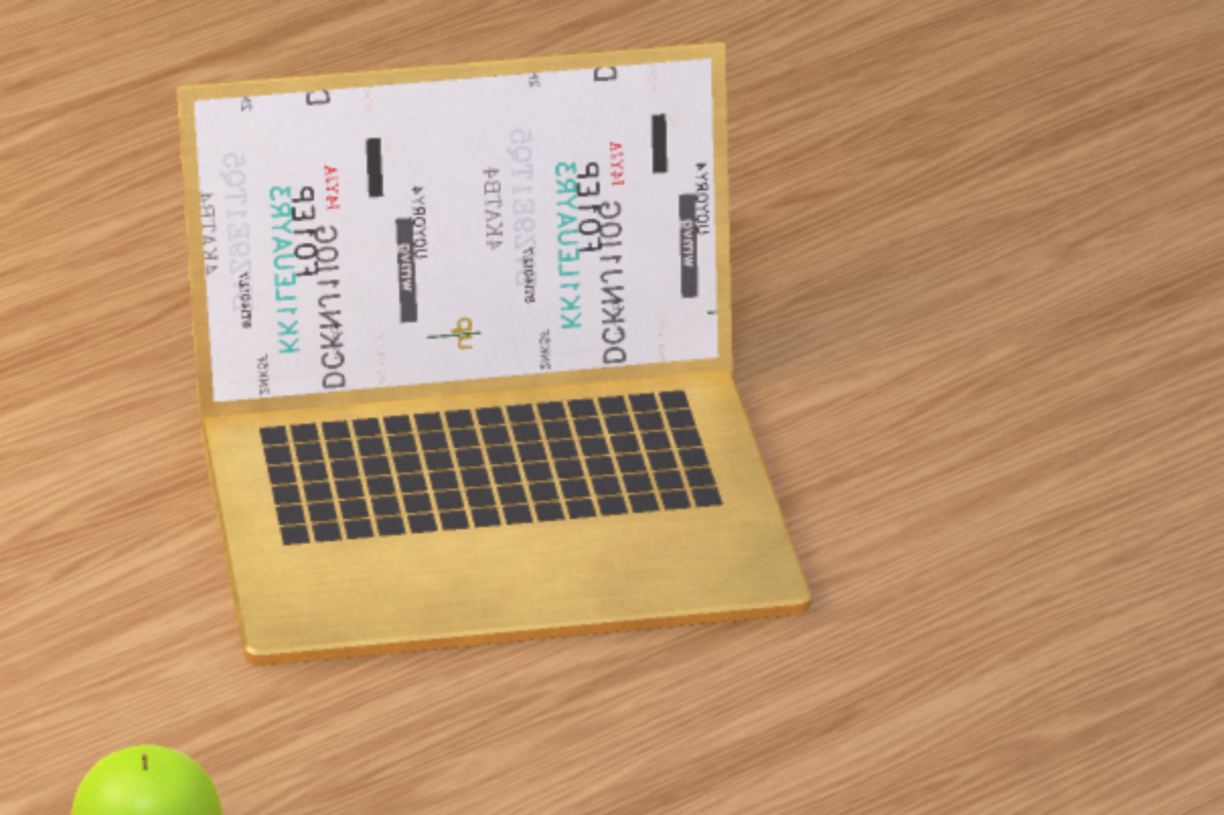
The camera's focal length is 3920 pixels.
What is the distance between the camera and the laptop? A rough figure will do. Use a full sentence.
The laptop sits 2.4 m from the camera.
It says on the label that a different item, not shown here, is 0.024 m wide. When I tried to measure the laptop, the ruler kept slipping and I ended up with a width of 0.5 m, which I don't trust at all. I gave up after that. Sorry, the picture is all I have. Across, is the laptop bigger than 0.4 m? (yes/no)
No.
